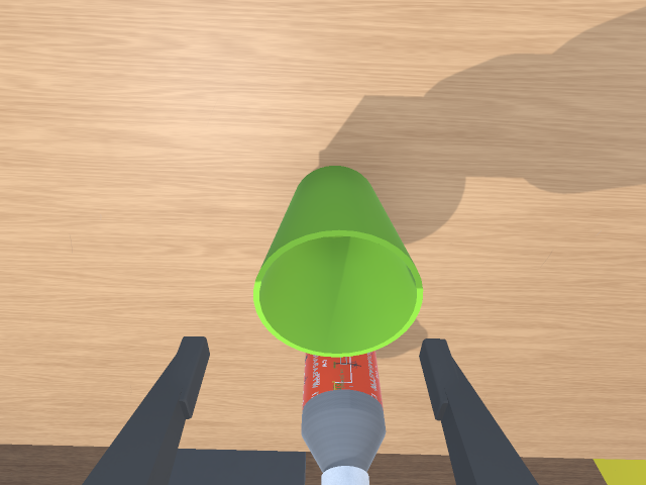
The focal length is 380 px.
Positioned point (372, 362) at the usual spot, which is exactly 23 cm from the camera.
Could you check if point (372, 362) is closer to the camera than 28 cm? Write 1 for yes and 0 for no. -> 1
